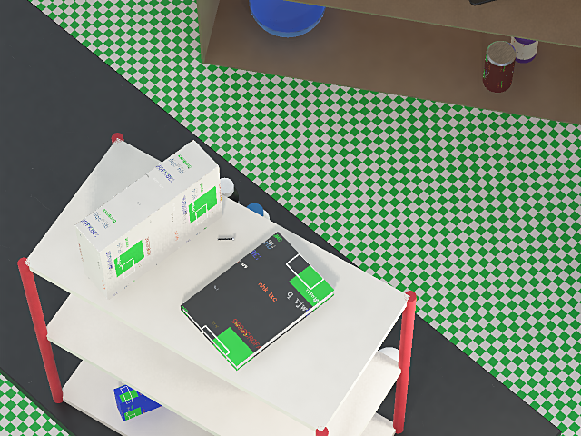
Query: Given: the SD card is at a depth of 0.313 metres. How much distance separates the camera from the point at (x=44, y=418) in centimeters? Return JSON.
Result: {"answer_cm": 457}
